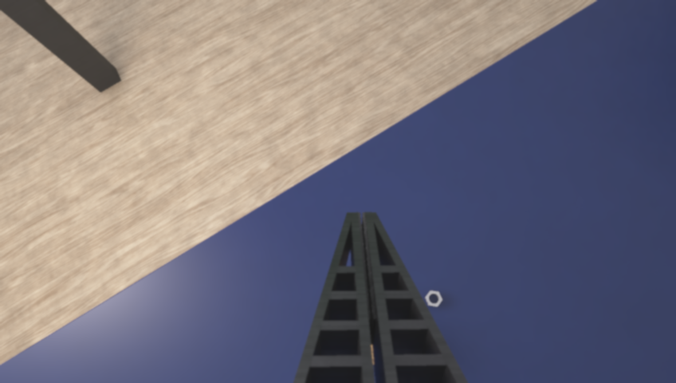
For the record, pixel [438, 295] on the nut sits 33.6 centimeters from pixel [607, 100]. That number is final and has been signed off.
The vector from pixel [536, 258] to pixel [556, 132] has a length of 16.9 centimeters.
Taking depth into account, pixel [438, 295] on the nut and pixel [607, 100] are 33.6 centimeters apart.
